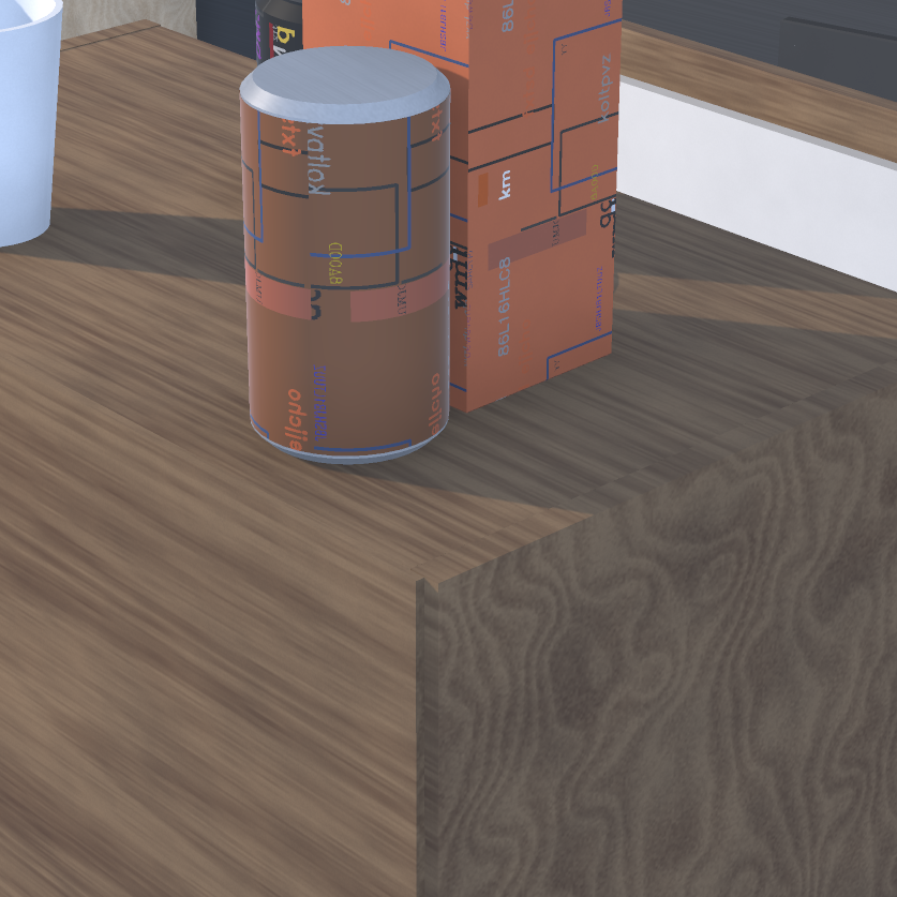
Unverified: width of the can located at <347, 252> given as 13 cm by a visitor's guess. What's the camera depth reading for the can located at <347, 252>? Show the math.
Real size ≈ 6.5 cm
Edge pixels: (244, 255), (449, 255)
Size in pixels = 449 − 244 = 205 px
Focal length ≈ 2740 px
Depth = focal length × real size ÷ size in pixels = 2740 × 6.5 ÷ 205 = 86.9 cm
